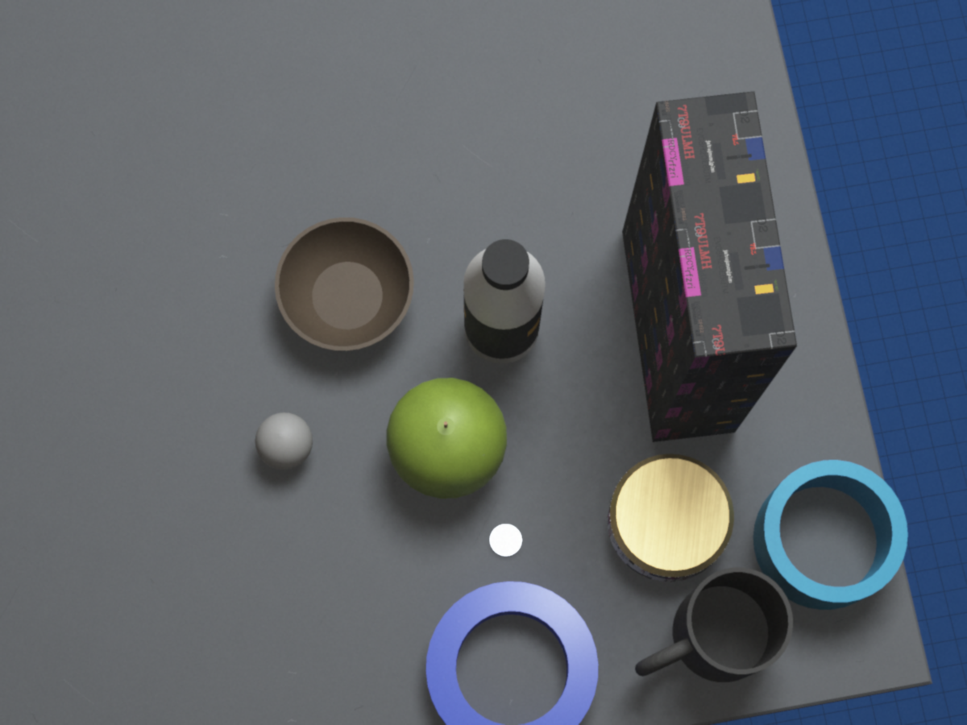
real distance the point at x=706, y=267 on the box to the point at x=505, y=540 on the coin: 29.5 cm
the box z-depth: 100.8 cm
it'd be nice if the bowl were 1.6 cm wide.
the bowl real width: 9.7 cm
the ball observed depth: 119.2 cm
